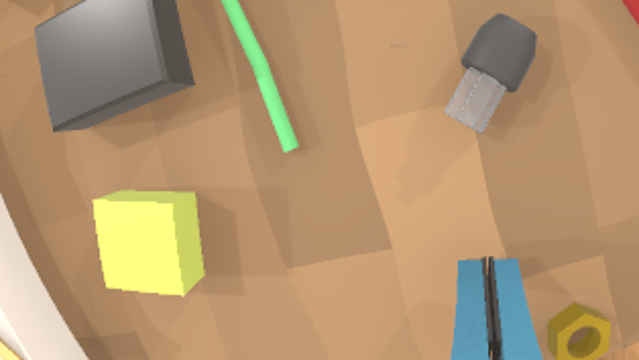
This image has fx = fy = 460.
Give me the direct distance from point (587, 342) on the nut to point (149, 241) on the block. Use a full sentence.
Measured point to point, point (587, 342) on the nut and point (149, 241) on the block are 14.6 centimeters apart.

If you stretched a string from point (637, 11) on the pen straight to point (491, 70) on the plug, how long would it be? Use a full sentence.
A straight line from point (637, 11) on the pen to point (491, 70) on the plug would be 5.7 centimeters long.

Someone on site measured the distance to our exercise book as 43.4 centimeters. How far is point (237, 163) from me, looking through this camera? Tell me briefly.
The distance between the lens and point (237, 163) is 14.4 centimeters.

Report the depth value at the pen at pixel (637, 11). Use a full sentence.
The distance between the lens and the pen at pixel (637, 11) is 11.2 centimeters.

